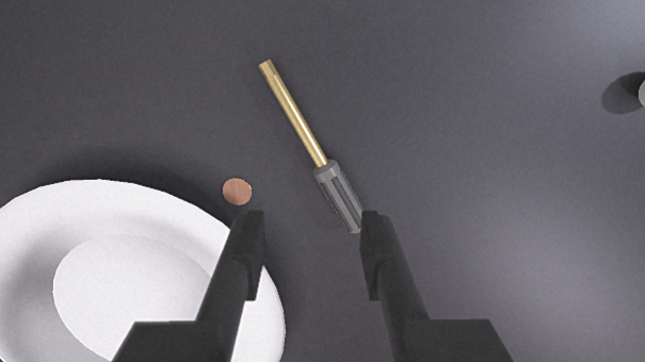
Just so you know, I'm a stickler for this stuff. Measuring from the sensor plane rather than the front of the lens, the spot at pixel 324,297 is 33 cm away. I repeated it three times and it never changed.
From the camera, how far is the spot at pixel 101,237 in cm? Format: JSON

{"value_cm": 30.4}

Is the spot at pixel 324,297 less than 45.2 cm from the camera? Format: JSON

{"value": true}

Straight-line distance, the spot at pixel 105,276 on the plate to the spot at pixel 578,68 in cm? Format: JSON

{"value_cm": 40.7}

